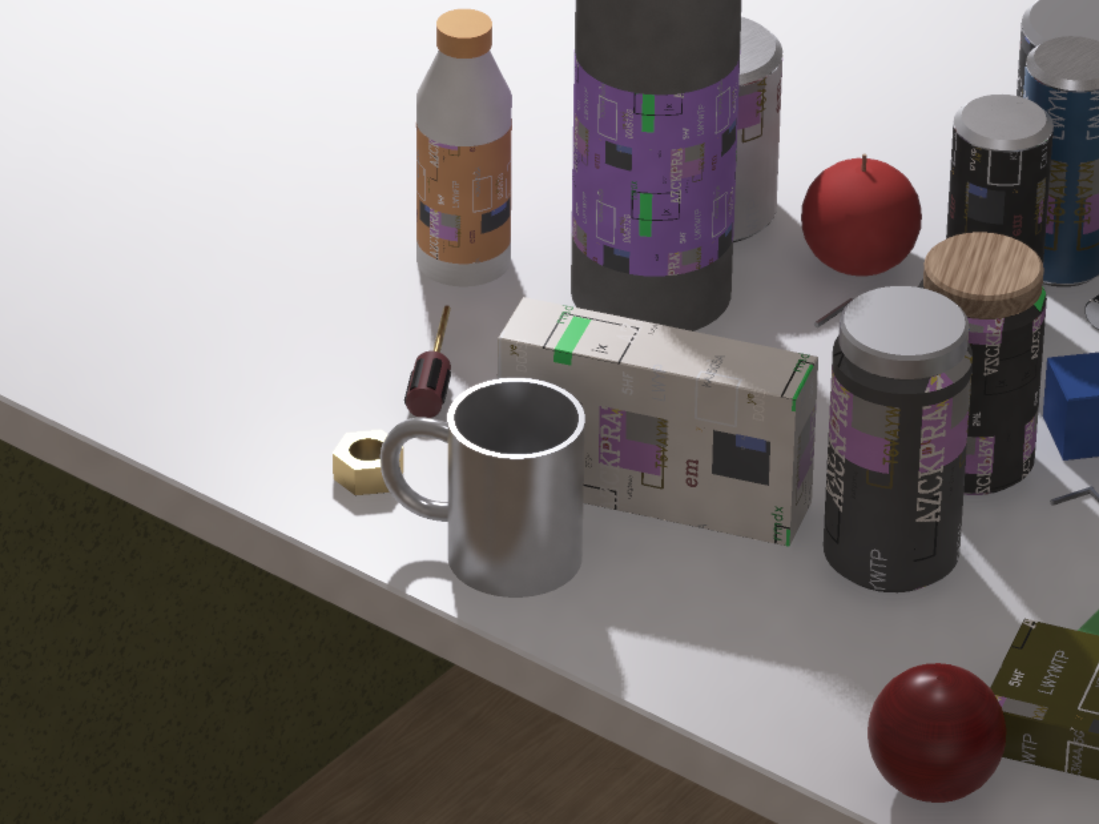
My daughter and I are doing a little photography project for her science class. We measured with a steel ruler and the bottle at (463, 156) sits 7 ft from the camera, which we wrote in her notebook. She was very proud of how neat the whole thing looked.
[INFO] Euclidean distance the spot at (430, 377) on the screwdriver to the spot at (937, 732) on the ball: 1 ft
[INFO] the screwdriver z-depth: 7 ft
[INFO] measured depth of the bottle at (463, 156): 7 ft
